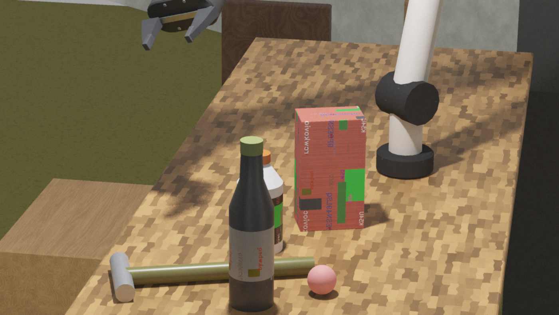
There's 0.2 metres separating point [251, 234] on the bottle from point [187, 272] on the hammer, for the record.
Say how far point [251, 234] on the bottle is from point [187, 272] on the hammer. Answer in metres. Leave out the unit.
0.2
